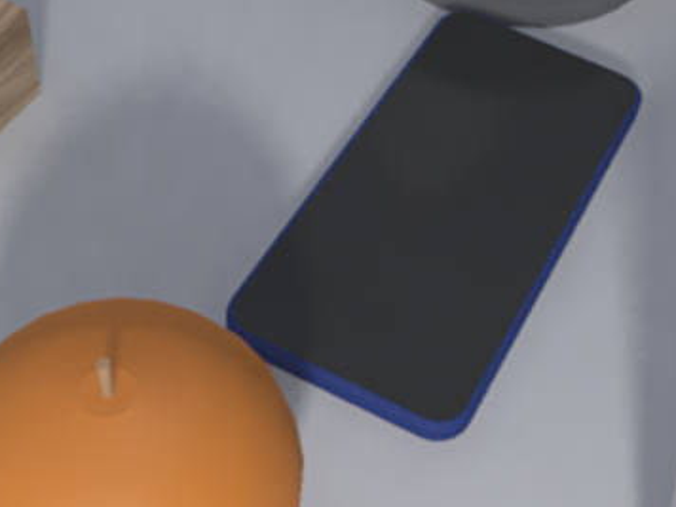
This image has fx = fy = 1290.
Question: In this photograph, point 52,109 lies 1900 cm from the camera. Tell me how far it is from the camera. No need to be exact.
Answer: That 1900 cm doesn't fit this picture. I'd estimate 39 cm.

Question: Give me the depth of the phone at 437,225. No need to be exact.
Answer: approximately 36 cm

